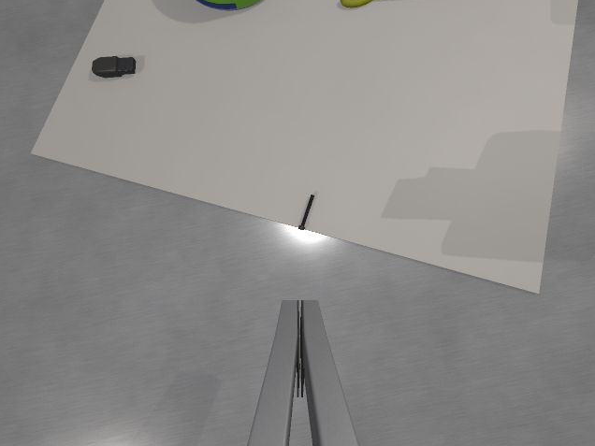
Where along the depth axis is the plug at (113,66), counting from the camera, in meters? 0.221
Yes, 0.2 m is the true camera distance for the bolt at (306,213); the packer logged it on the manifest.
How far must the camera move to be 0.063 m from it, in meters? 0.137
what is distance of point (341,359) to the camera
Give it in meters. 0.186
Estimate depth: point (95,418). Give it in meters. 0.186
